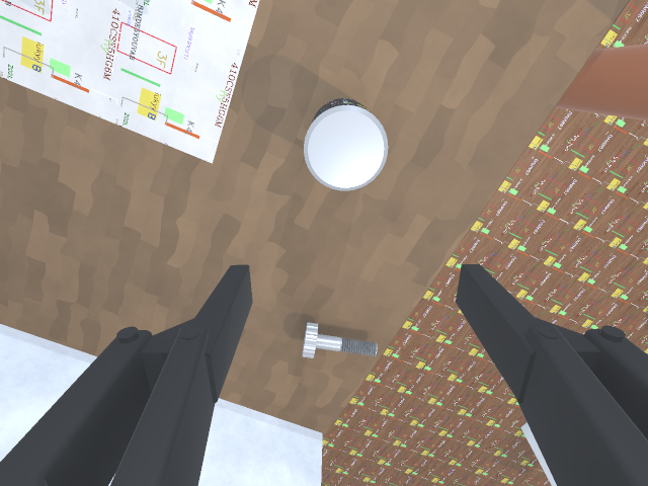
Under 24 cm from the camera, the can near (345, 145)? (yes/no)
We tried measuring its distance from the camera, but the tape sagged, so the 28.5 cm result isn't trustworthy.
no
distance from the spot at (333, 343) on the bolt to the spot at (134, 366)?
43.8 cm
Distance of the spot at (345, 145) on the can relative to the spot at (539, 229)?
115.3 cm
